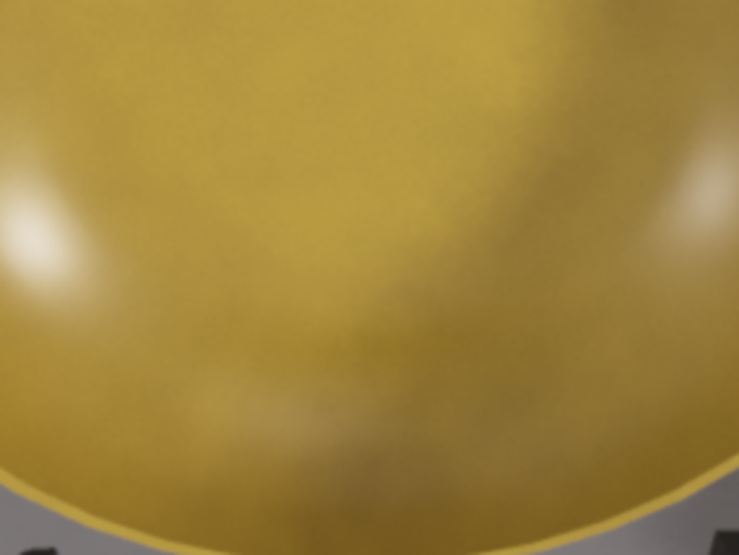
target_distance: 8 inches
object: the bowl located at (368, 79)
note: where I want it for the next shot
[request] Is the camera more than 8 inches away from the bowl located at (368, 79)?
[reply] Nope
